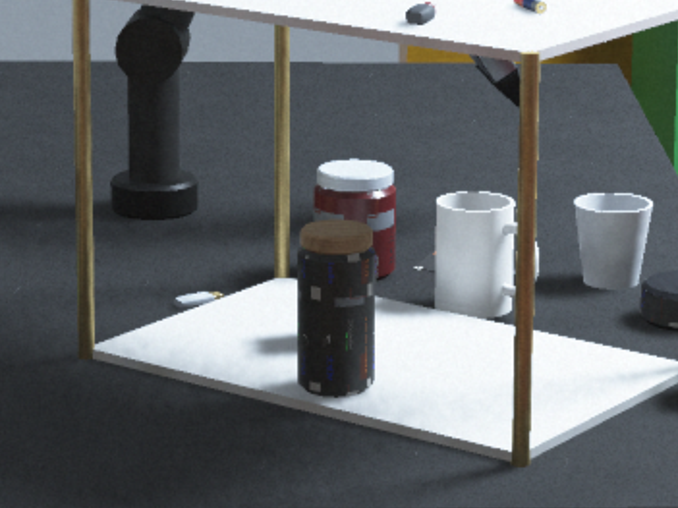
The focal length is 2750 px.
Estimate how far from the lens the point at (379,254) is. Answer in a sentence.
The point at (379,254) sits about 258 centimeters away.
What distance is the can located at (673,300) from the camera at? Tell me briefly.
Roughly 243 centimeters from the viewpoint.
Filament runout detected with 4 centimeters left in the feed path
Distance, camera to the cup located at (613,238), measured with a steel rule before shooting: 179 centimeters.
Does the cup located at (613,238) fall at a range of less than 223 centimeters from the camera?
yep
